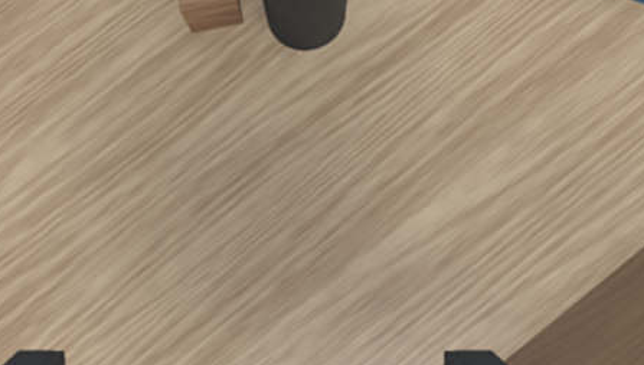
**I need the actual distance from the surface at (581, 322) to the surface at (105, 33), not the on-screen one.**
Going straight from the surface at (581, 322) to the surface at (105, 33) covers 42 inches.

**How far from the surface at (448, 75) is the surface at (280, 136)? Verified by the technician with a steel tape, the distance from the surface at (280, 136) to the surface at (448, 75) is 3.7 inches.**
From the surface at (280, 136) to the surface at (448, 75) it is 3.7 inches.

